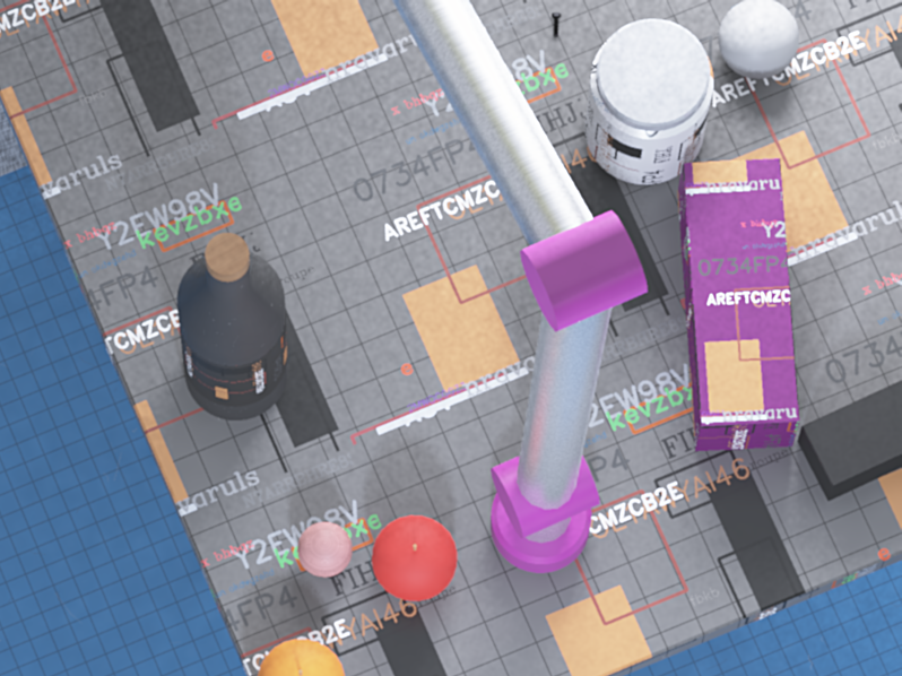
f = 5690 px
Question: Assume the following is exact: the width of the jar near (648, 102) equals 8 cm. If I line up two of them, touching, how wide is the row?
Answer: 16 cm

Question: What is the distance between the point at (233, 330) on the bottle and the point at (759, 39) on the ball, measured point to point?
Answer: 45 cm

